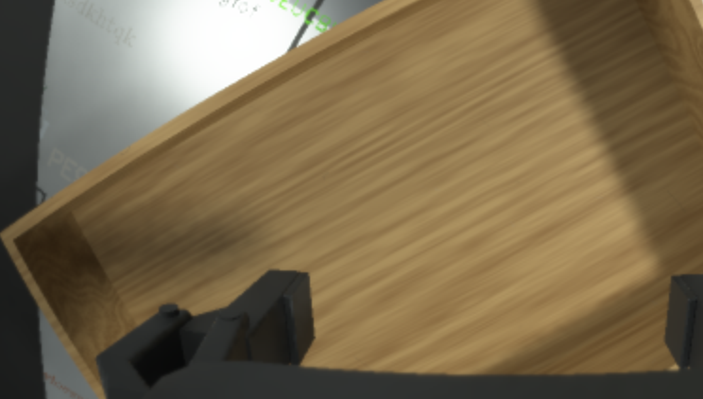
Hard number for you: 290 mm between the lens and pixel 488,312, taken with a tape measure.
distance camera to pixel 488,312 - 290 mm
